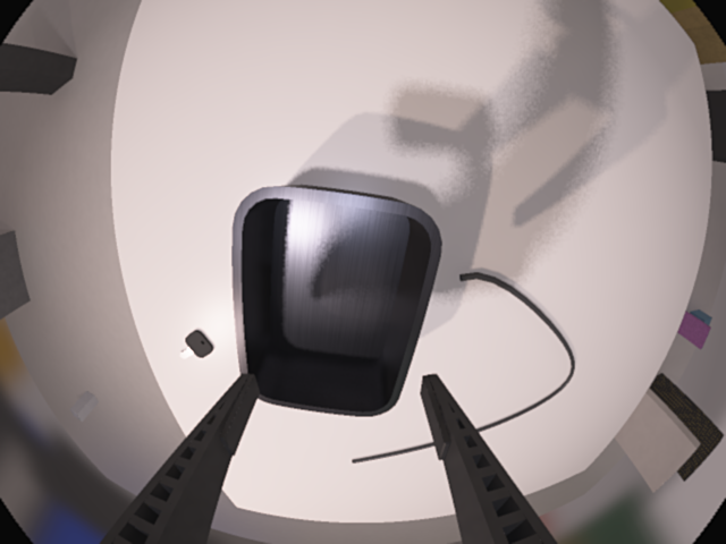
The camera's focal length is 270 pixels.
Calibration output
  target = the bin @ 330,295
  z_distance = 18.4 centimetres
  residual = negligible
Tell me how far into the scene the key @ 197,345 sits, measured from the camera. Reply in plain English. That's 19.8 centimetres.
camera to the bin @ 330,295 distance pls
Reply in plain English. The stated value is 18.4 centimetres.
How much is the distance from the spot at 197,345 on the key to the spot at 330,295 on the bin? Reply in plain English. It comes to 13.3 centimetres.
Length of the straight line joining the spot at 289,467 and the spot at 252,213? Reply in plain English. I get 31.8 centimetres.
